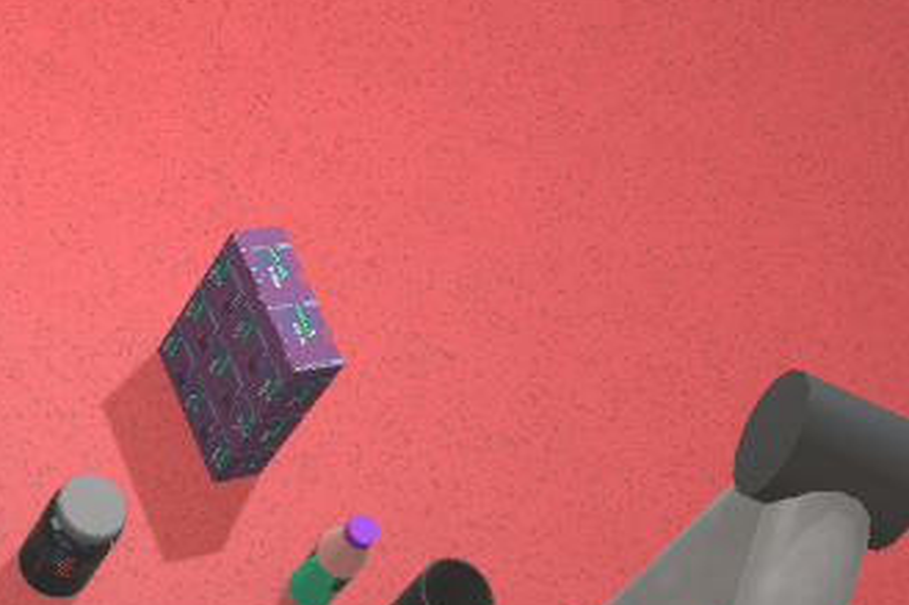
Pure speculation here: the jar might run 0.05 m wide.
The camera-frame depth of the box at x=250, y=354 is 2.02 m.
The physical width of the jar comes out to 0.06 m.
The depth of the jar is 1.9 m.
